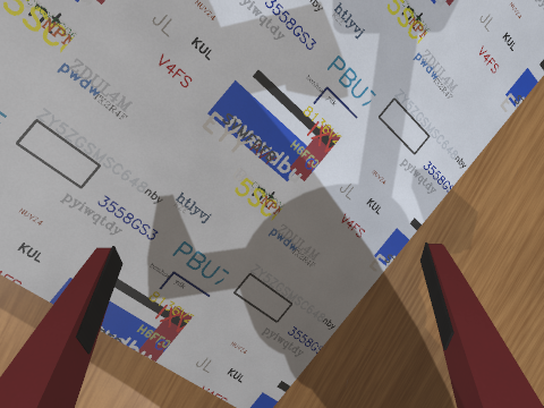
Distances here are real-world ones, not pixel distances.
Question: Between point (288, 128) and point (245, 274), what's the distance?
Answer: roughly 2.8 in

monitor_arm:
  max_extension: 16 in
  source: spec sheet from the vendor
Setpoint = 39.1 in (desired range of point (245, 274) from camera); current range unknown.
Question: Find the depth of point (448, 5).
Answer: roughly 7.8 in

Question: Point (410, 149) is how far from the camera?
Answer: roughly 8.3 in

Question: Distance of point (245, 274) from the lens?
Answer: roughly 8 in

